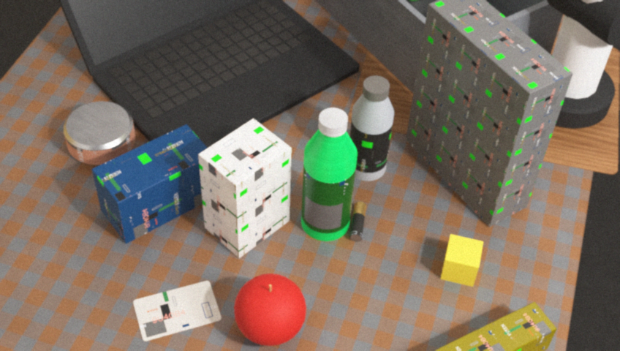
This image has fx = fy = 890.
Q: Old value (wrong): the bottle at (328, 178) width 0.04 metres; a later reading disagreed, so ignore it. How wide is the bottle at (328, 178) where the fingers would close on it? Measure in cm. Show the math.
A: Distance ~ 96.7 cm
Edges: (303, 173), (354, 175)
Size in pixels = sqrt((354 - 303)**2 + (175 - 173)**2) = 51 px
Actual size = distance * size in pixels / focal length = 96.7 * 51 / 890 = 5.5 cm
